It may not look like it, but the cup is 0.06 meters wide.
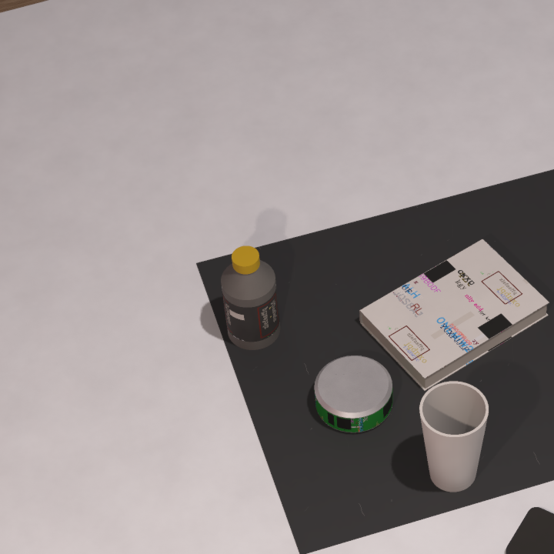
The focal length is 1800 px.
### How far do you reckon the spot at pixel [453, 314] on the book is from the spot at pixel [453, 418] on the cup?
around 0.17 meters

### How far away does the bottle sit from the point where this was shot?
around 1.89 meters

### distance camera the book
around 1.95 meters

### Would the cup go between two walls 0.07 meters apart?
yep

